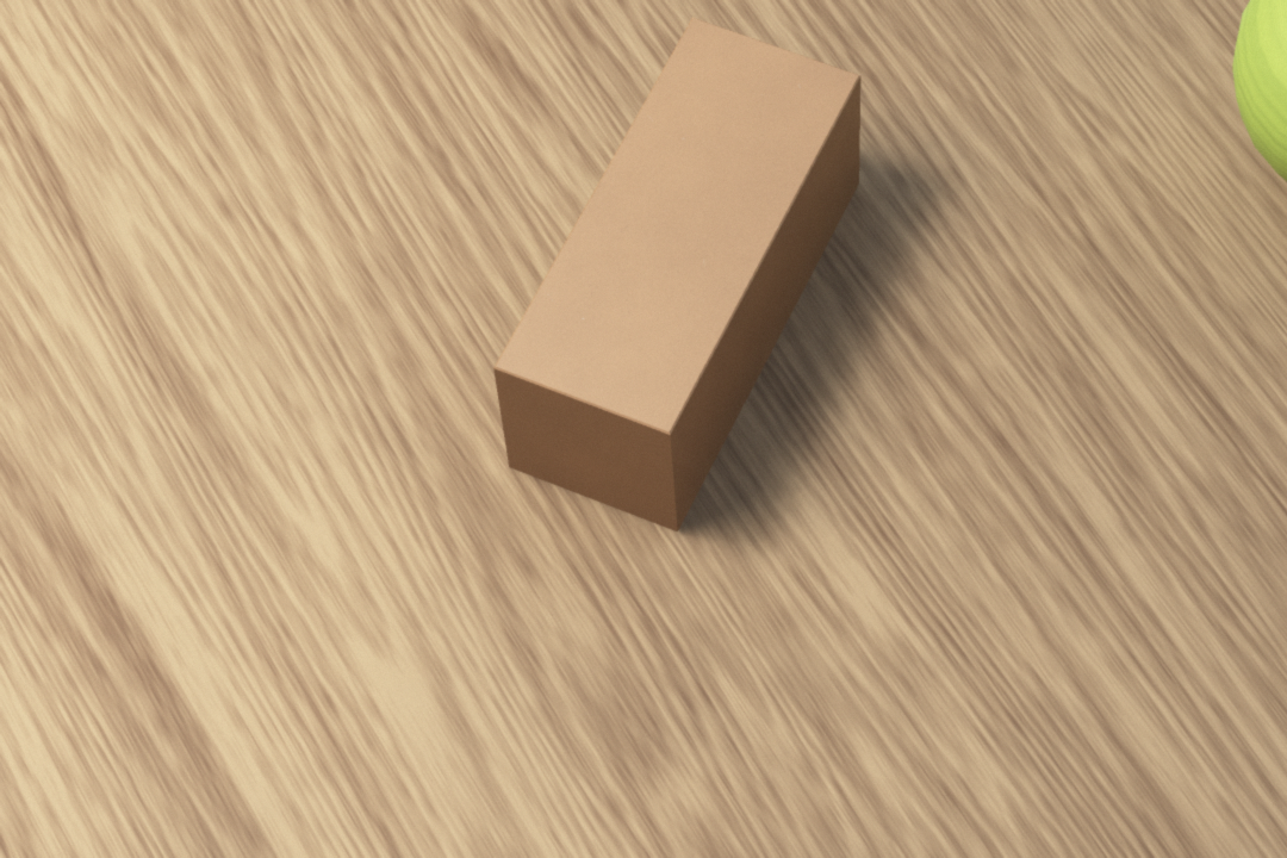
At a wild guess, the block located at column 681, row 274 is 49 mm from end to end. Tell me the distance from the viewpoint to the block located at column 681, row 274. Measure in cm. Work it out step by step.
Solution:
Actual span ≈ 11.7 cm
Edge pixels: (565, 488), (792, 52)
Span in the image = √((792 − 565)² + (488 − 52)²) = 492 px
Focal length ≈ 3440 px
Depth = focal length × actual span ÷ span in the image = 3440 × 11.7 ÷ 492 = 81.8 cm
